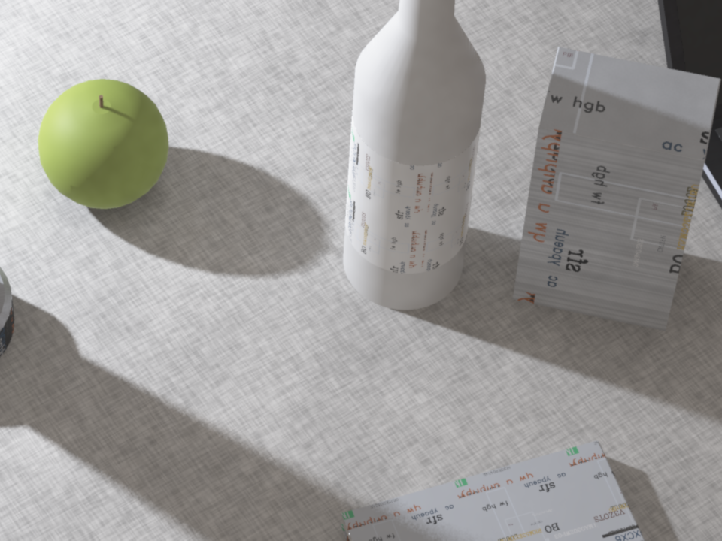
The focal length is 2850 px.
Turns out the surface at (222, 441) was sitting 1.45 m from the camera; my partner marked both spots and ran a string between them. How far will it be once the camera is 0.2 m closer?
1.25 m
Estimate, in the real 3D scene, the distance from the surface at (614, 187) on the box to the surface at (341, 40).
0.25 m
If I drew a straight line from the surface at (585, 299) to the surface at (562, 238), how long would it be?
0.05 m
